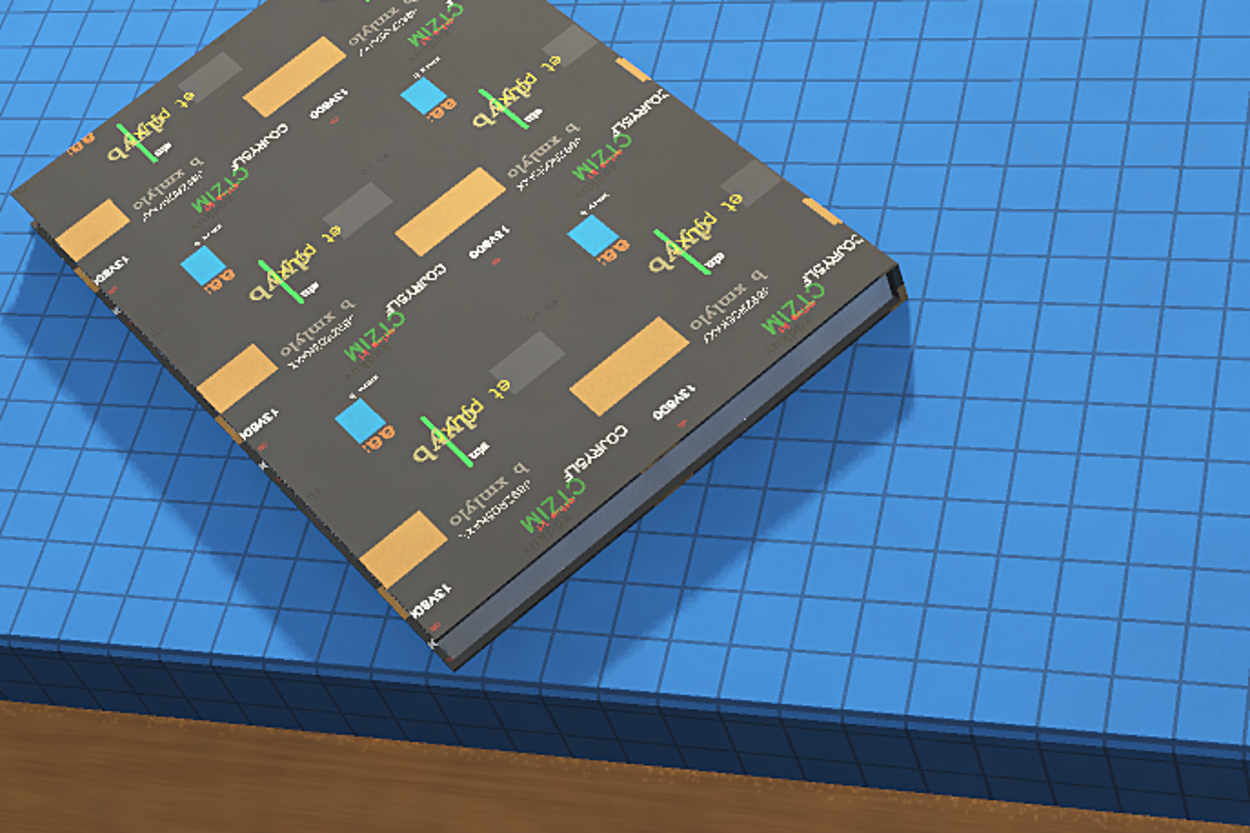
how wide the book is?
Something like 13 centimeters.
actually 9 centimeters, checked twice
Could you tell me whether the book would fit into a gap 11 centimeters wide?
yes
